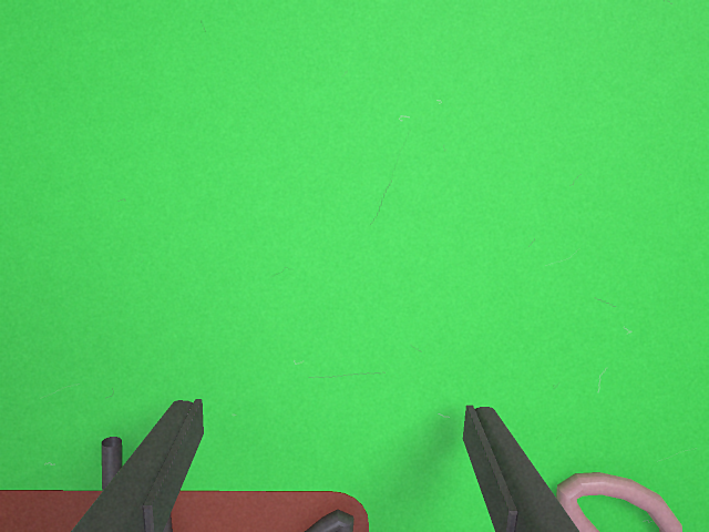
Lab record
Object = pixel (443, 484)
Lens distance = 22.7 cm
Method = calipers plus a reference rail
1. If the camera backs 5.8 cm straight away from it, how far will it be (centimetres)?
28.5
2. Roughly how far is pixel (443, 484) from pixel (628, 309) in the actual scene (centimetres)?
10
